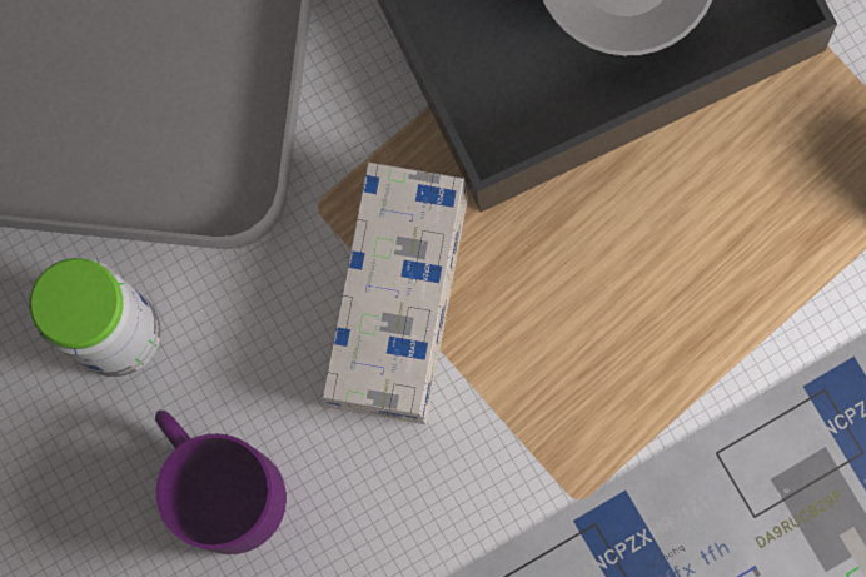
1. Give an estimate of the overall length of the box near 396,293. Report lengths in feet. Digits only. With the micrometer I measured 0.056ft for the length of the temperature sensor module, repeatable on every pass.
0.6
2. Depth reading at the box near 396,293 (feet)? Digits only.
5.2
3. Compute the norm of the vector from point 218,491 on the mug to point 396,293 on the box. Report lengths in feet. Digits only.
0.7
